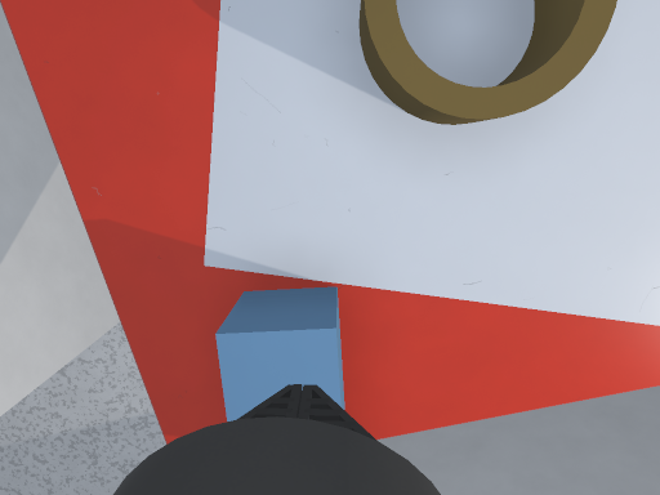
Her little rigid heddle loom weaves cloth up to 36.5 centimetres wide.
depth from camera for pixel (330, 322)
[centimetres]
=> 20.1 centimetres
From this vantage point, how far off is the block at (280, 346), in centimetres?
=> 19.7 centimetres
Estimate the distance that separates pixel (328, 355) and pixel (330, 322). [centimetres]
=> 1.5 centimetres
